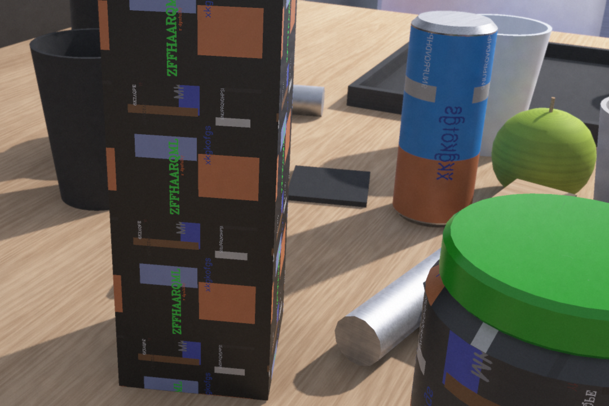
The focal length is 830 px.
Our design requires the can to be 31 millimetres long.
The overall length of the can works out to 139 millimetres.
